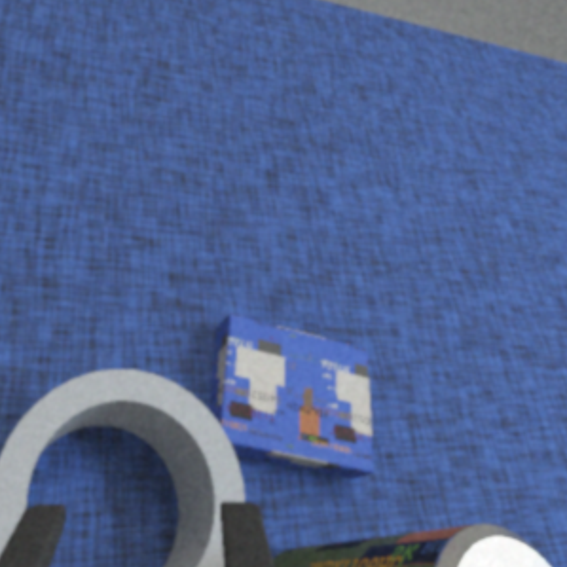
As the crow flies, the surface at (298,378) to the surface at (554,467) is 18.7 cm.
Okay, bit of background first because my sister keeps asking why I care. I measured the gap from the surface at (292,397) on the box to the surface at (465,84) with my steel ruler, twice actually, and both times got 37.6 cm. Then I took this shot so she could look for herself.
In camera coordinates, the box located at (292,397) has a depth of 32.9 cm.
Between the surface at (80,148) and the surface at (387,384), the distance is 23.4 cm.
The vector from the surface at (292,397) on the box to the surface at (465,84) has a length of 37.6 cm.
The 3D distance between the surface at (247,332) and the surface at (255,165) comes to 13.4 cm.
